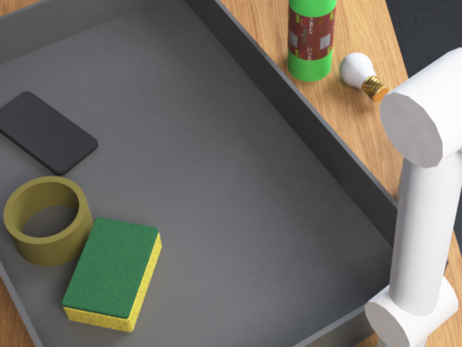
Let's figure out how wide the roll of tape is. Approximately 3.5 inches.
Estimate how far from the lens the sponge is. Approximately 34.7 inches.
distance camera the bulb Approximately 41.8 inches.
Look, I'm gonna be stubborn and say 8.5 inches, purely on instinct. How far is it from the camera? Approximately 41.8 inches.
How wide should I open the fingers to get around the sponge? Approximately 3.1 inches.
